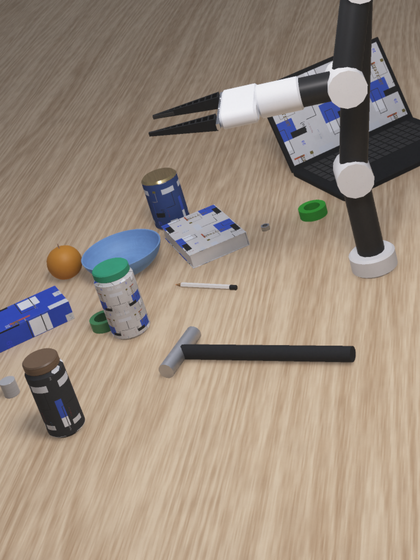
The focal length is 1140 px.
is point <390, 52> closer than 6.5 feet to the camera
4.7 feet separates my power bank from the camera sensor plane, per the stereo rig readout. no
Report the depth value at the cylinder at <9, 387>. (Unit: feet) approximately 6.3 feet
